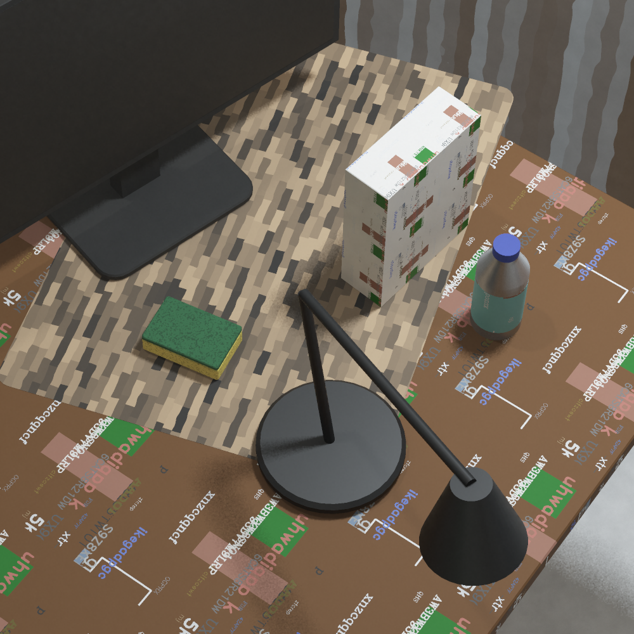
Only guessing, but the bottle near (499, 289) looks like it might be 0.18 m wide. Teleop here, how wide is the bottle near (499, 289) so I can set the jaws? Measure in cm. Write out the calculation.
Depth ≈ 228.9 cm
Edge pixels: (474, 282), (526, 290)
Size in the image = √((526 − 474)² + (290 − 282)²) = 53 px
Focal length ≈ 2070 px
True size = depth × size in the image / focal length = 228.9 × 53 / 2070 = 5.9 cm
